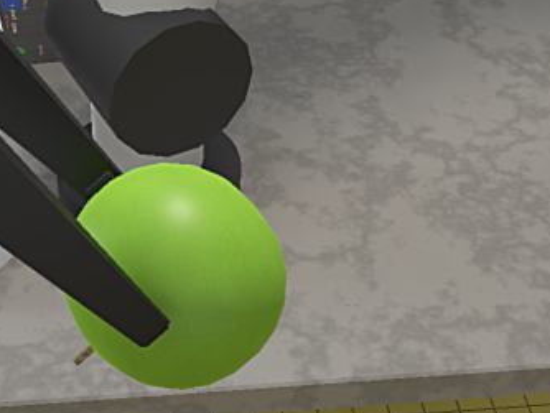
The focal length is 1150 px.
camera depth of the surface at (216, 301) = 0.308 m
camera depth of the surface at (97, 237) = 0.313 m
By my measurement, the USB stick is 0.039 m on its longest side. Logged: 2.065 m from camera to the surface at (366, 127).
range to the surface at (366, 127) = 2.065 m
